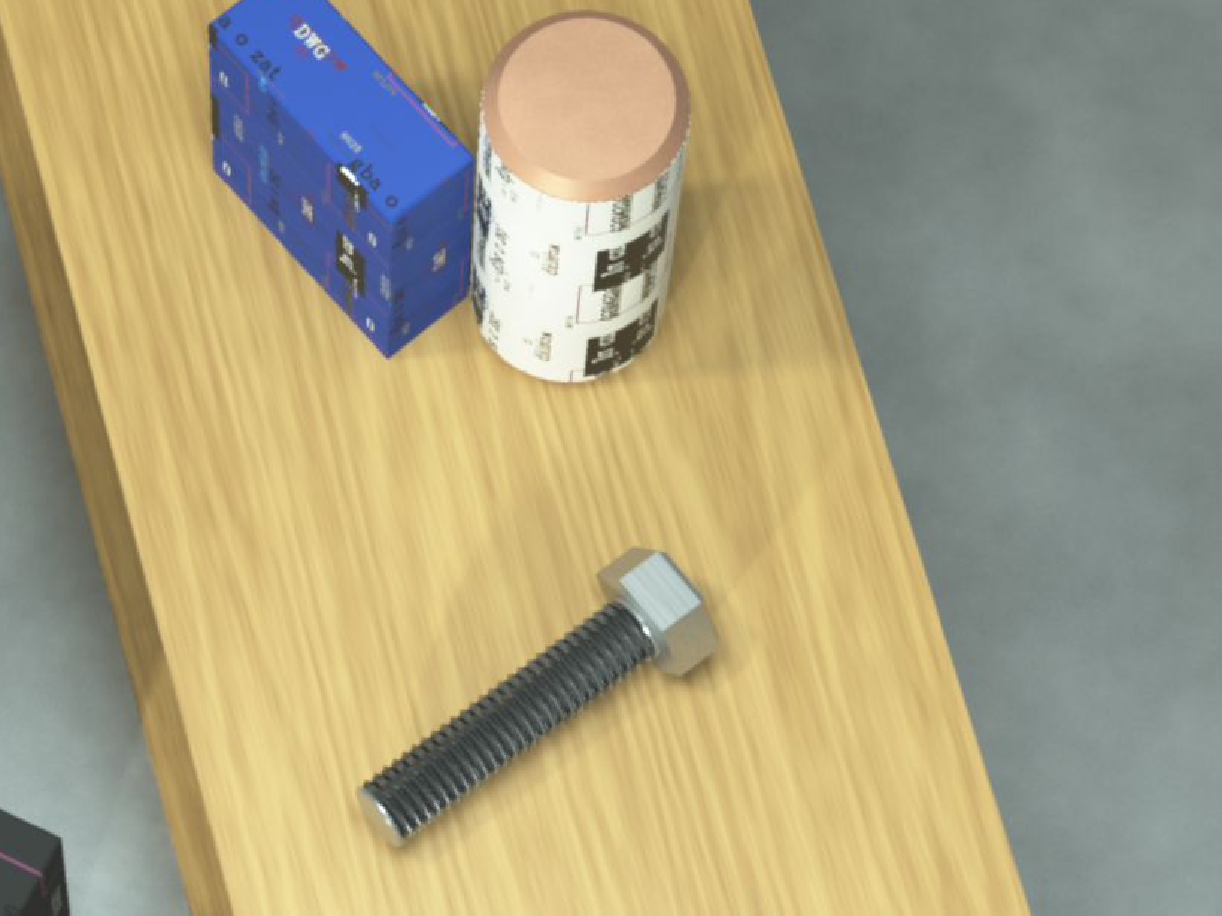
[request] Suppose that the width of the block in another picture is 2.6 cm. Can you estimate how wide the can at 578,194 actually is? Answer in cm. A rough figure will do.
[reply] I'd say 5 cm.
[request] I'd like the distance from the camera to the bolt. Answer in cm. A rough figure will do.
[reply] That's 172 cm.
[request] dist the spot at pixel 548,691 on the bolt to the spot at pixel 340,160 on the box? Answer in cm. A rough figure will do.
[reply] roughly 15 cm
